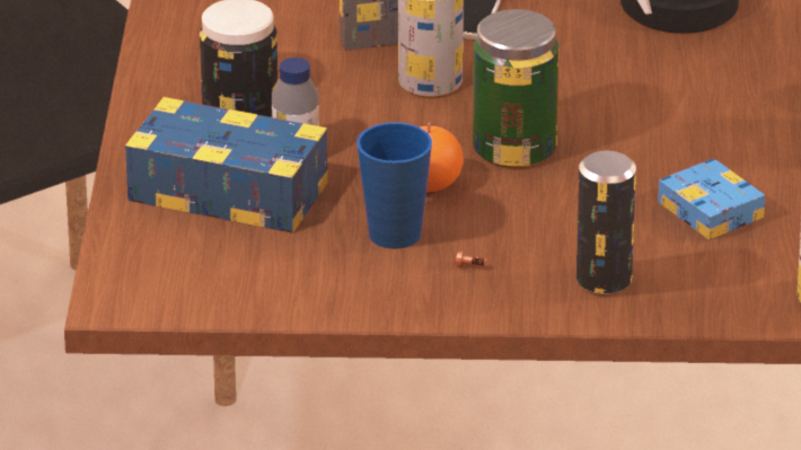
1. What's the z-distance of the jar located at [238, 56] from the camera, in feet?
12
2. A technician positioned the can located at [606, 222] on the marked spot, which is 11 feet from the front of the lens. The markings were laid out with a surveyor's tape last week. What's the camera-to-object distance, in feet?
11
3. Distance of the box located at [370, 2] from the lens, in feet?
12
